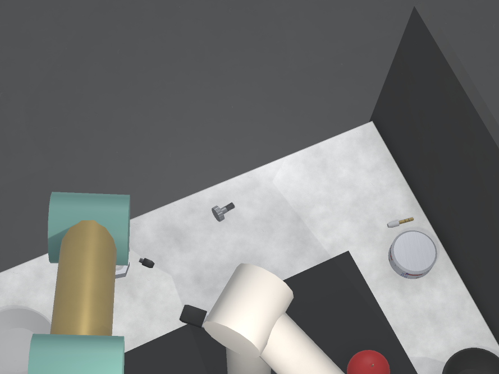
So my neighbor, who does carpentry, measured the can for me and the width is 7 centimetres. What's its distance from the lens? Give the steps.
True size ≈ 7.0 cm, as given
Opposite edges: (392, 244), (433, 265)
Size in the image = √((433 - 392)² + (265 - 244)²) = 46 px
Focal length ≈ 1170 px
Depth = focal length × true size / size in the image = 1170 × 7.0 / 46 = 178.0 cm
